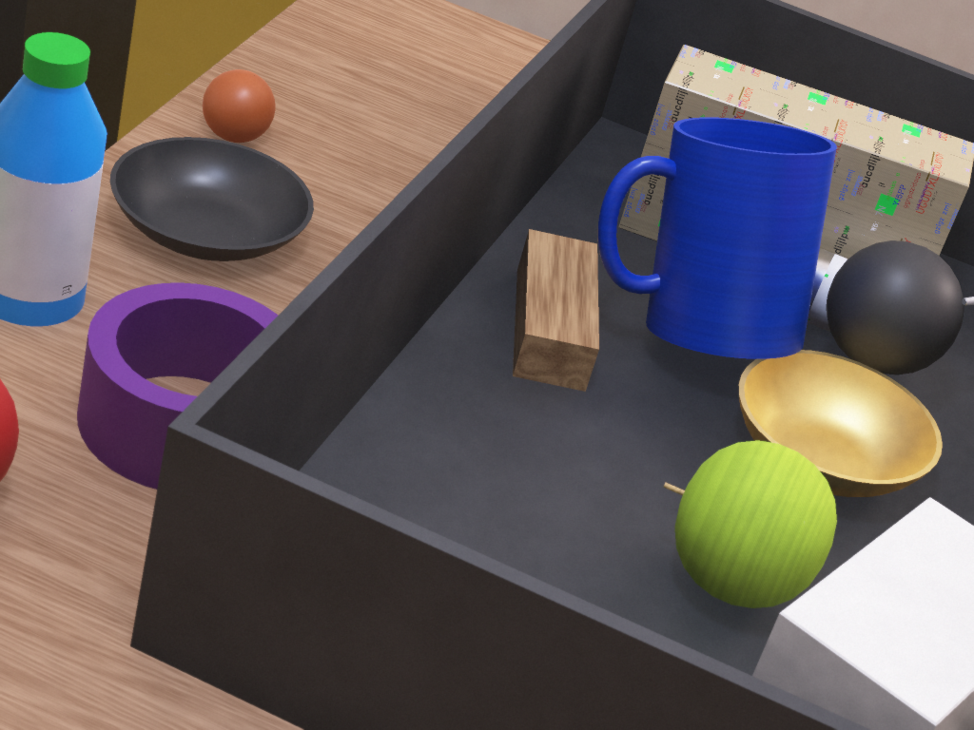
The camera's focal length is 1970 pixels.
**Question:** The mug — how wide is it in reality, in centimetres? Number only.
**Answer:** 11.7

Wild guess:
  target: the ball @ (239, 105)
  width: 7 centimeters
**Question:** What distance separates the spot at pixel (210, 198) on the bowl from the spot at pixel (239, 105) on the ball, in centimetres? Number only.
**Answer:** 6.6

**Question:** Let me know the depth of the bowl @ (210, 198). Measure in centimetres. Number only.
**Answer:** 110.9

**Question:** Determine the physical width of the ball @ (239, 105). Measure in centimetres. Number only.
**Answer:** 4.1

